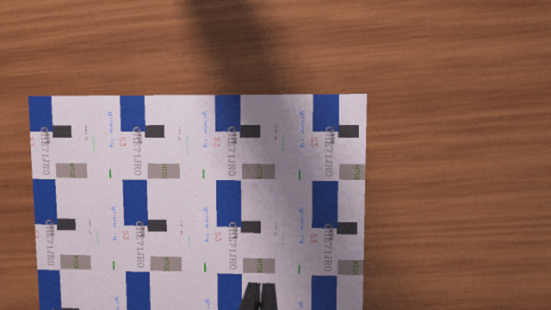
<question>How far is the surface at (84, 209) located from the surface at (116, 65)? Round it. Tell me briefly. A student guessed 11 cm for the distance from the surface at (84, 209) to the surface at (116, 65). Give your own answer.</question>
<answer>Around 13 cm.</answer>
